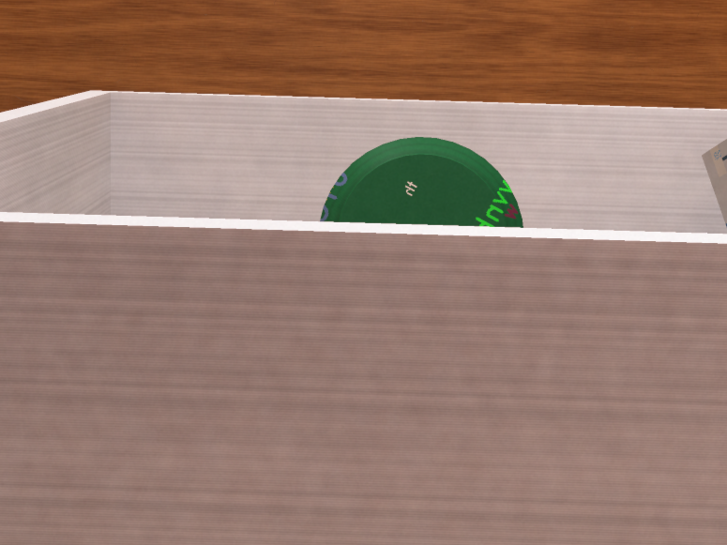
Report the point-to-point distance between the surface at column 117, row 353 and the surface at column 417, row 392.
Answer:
4.8 centimeters
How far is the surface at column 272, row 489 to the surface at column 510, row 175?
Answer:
39.8 centimeters
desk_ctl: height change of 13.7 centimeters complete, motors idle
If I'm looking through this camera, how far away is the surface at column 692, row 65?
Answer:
99.7 centimeters
